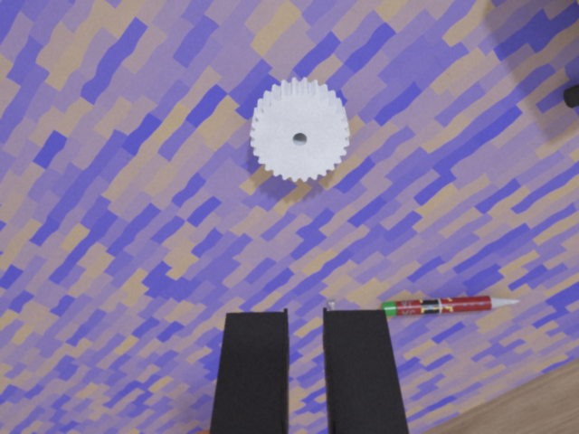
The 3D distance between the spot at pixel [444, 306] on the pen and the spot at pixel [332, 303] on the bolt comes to 3.2in.
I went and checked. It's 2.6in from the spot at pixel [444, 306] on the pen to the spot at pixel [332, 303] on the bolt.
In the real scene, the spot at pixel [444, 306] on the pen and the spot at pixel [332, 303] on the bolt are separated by 2.6in, point to point.
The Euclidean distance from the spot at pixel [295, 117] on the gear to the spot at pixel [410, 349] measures 7.5in.
